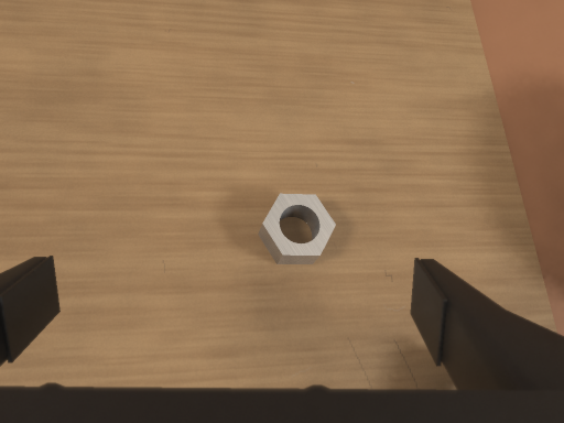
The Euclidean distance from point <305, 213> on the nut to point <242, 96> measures 65 millimeters.
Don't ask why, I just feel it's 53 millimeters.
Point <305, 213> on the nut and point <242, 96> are 65 millimeters apart.
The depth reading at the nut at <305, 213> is 209 millimeters.
